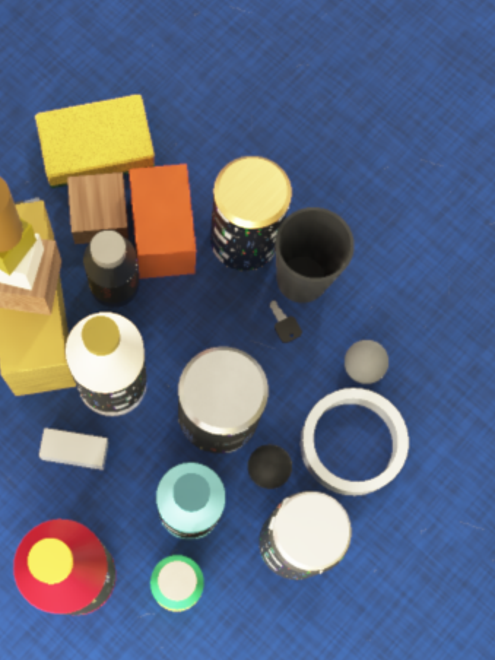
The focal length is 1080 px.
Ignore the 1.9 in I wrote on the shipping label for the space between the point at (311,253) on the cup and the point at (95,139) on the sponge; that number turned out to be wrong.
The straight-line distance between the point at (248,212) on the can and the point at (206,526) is 10.4 in.
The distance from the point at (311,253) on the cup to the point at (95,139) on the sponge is 9.2 in.
